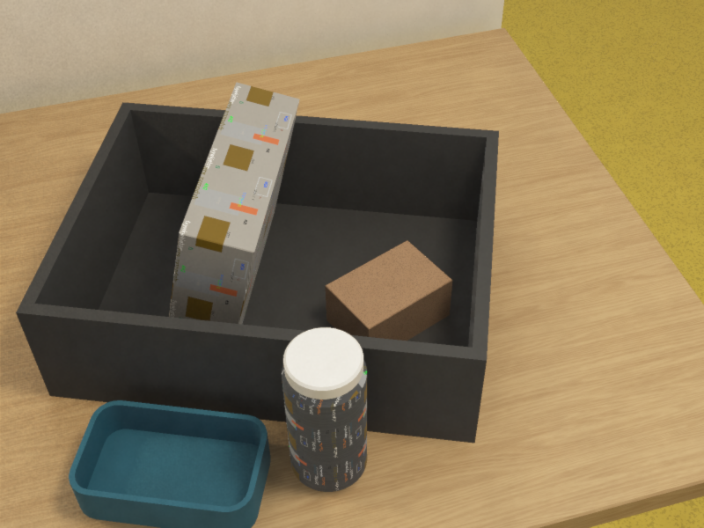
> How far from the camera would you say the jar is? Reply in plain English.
About 72.8 cm from the camera.
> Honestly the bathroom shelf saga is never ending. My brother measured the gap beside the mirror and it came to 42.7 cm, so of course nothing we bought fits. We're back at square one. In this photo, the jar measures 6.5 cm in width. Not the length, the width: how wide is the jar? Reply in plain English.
6.5 cm
